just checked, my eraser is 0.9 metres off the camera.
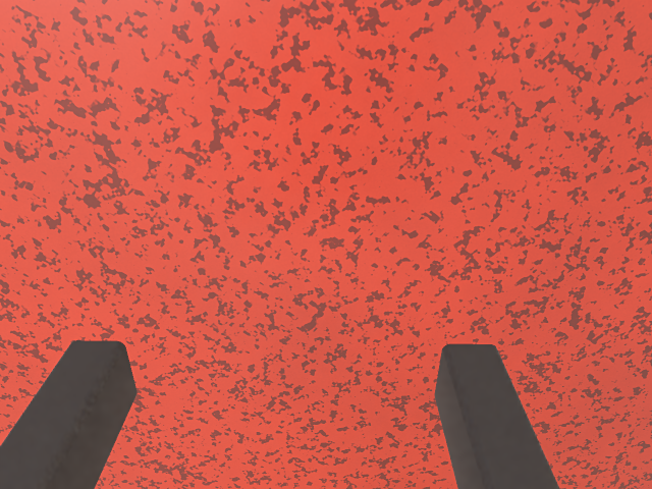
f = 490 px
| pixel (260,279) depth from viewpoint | 0.19 metres |
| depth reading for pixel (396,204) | 0.175 metres |
